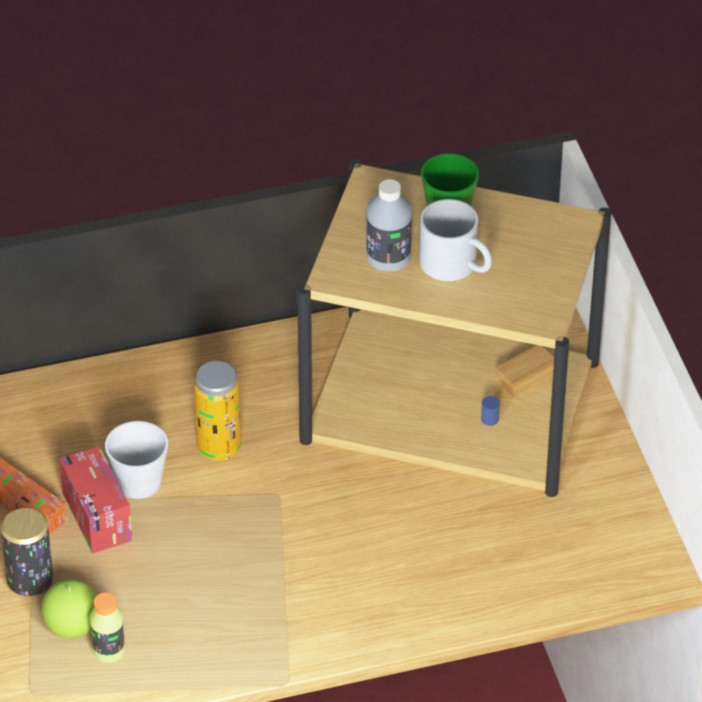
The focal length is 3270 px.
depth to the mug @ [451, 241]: 4.54 m.
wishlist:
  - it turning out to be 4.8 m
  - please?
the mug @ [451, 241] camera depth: 4.54 m.
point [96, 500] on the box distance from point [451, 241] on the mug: 0.62 m.
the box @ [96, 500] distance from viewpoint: 4.63 m.
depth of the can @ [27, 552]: 4.53 m.
